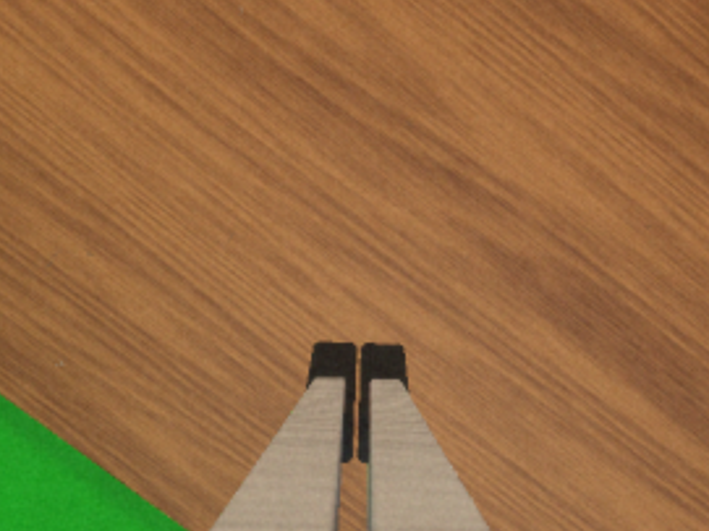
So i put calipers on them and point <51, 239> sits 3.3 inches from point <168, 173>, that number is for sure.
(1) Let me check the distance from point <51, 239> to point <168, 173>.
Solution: Between point <51, 239> and point <168, 173>, the distance is 3.3 inches.
